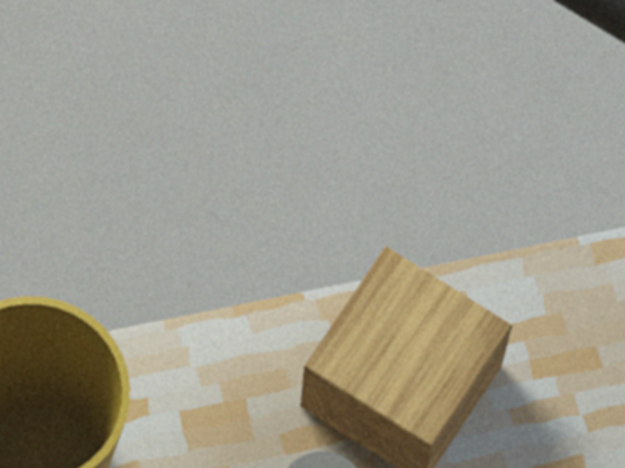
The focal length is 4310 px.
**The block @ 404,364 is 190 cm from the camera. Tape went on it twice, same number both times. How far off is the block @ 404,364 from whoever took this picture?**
190 cm.

